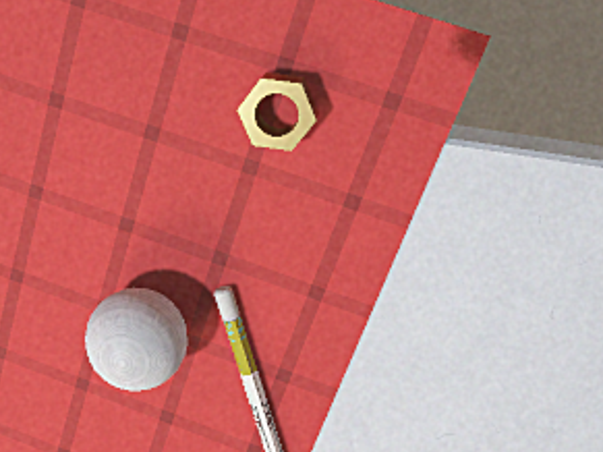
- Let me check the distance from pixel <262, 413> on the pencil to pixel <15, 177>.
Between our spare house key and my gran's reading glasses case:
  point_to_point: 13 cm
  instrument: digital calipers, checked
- approx. 14.9 cm
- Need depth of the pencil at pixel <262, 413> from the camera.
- approx. 36.8 cm
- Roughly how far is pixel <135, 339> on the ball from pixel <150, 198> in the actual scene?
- approx. 6 cm
